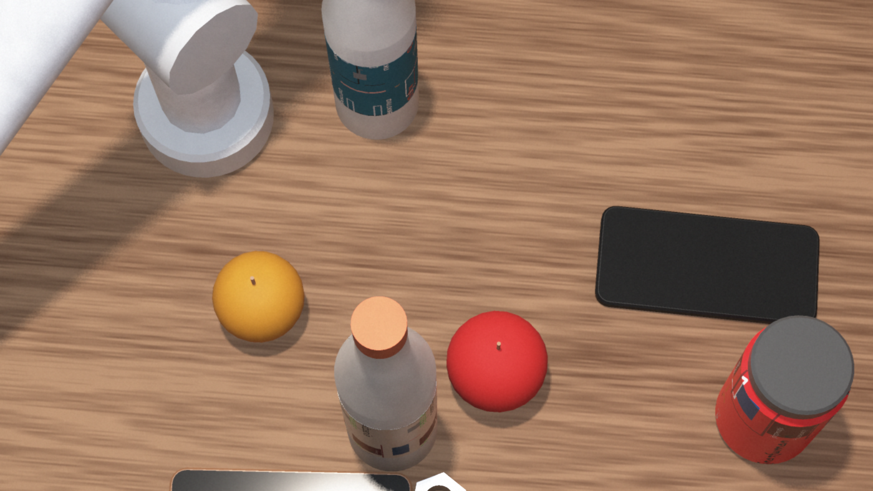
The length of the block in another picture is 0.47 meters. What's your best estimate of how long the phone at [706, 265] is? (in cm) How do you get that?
Distance from the camera ≈ 111.8 cm
Edge pixels: (598, 255), (818, 277)
Span in the image = sqrt((818 - 598)^2 + (277 - 255)^2) = 221 px
Focal length ≈ 1640 px
Actual span = distance from the camera * span in the image / focal length = 111.8 * 221 / 1640 = 15.1 cm
